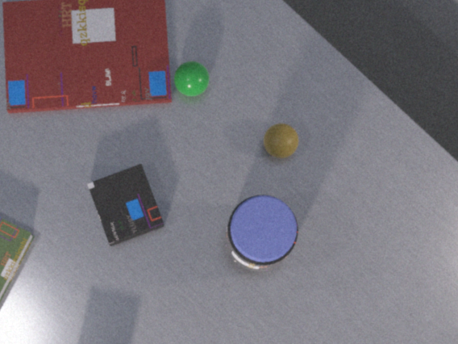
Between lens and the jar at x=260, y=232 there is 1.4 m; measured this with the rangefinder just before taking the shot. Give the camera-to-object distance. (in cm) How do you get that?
Distance ≈ 140.0 cm (as stated)
No estimate is needed, so the answer is 140.0 cm.
